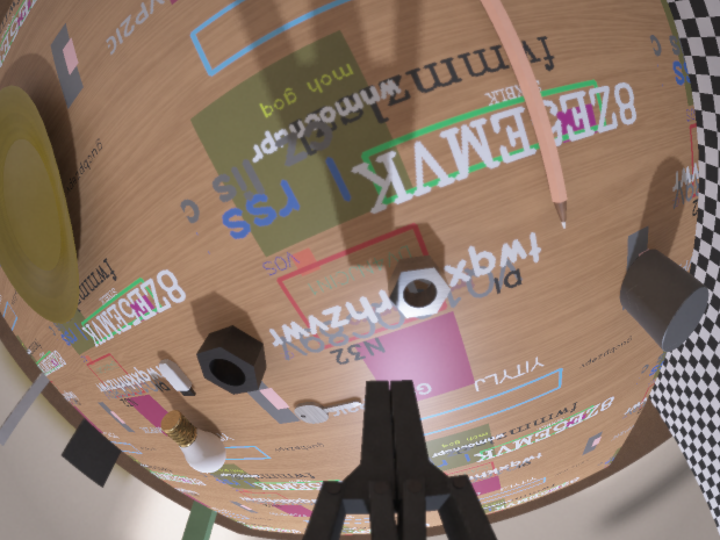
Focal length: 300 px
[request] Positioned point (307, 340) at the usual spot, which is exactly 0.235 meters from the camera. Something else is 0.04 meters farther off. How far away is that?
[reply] 0.275 meters
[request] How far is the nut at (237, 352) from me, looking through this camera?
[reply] about 0.214 meters
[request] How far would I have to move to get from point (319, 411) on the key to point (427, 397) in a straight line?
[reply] about 0.109 meters
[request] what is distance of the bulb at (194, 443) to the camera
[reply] about 0.282 meters
